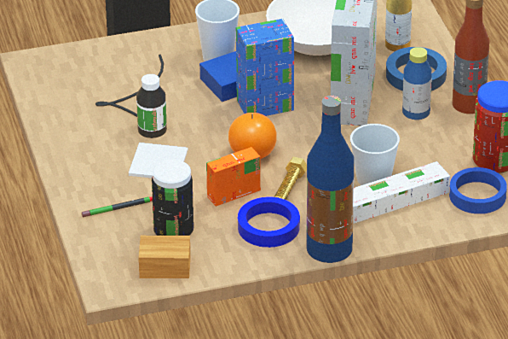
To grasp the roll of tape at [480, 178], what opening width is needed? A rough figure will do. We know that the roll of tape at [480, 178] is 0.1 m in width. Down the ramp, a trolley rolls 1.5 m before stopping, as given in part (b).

0.1 m

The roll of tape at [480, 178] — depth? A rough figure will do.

4.6 m

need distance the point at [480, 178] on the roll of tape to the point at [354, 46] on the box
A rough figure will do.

0.3 m

